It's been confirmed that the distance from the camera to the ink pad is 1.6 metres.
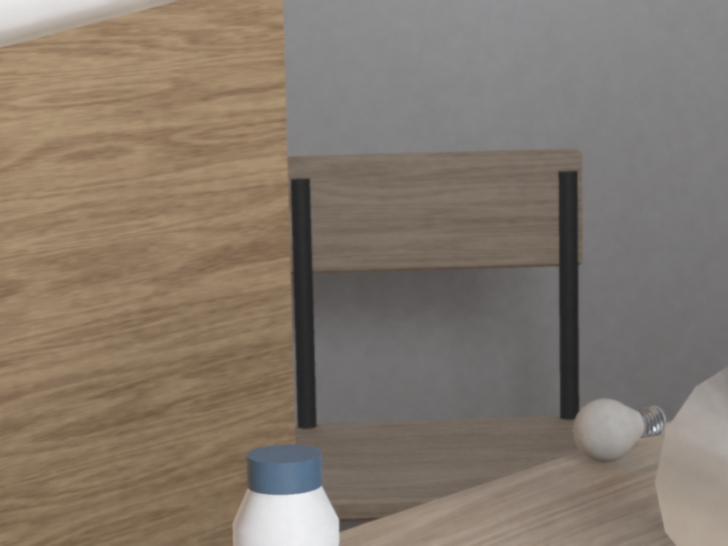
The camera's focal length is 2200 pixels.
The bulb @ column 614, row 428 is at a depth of 1.2 metres.
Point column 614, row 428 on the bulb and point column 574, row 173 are 1.9 metres apart.
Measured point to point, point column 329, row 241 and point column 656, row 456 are 1.9 metres apart.
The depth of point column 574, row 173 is 3.1 metres.
